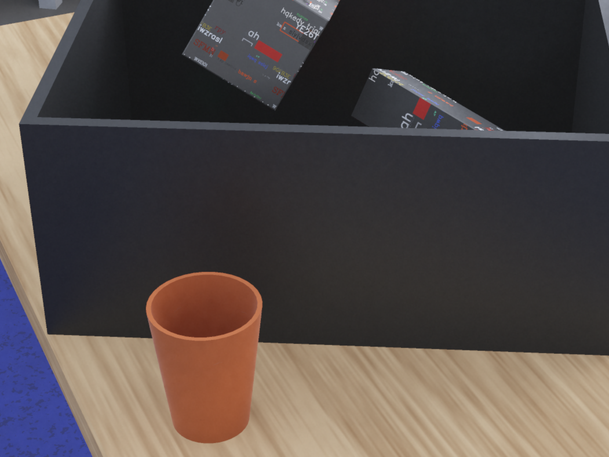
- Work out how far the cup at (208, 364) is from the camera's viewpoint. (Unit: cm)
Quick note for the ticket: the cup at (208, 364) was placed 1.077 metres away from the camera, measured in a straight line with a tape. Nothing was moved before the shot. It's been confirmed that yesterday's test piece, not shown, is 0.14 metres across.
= 107.7
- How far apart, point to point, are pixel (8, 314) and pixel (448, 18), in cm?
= 181.7
